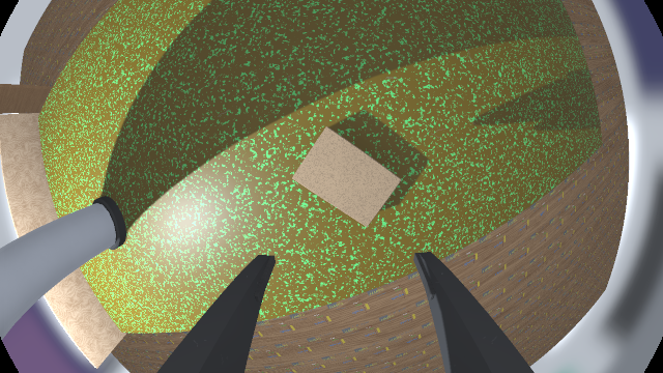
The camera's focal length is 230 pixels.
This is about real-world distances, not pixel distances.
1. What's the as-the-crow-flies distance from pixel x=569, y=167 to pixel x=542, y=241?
73.9 inches.
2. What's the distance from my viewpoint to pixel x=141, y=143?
9.1 inches.
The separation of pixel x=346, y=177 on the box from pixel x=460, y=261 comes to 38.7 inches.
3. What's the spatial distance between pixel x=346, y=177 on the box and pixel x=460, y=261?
38.7 inches.
